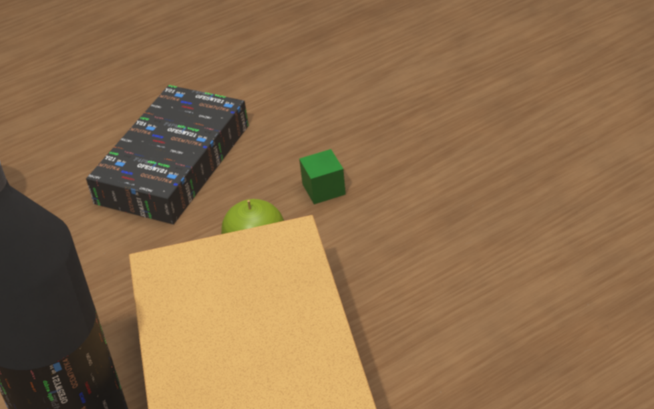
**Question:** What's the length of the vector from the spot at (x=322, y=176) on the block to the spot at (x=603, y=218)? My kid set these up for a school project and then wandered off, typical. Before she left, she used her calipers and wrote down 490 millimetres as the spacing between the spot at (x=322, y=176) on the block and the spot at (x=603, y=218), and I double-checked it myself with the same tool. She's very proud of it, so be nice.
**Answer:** 490 millimetres

